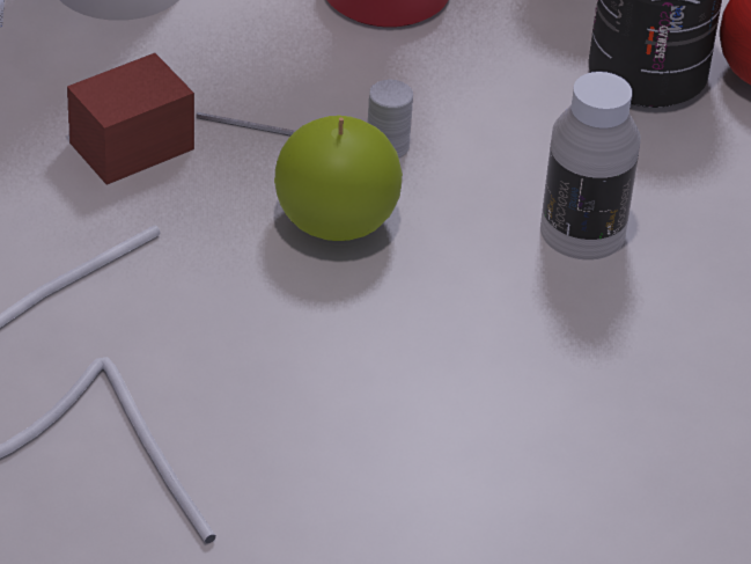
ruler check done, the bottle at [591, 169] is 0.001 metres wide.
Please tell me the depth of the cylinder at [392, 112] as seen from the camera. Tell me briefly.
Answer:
Estimated at 1.32 metres.
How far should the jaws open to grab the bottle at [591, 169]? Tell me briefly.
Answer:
0.001 metres can't be right. It looks like about 0.05 metres.
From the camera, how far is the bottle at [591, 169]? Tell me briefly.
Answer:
About 1.24 metres from the camera.
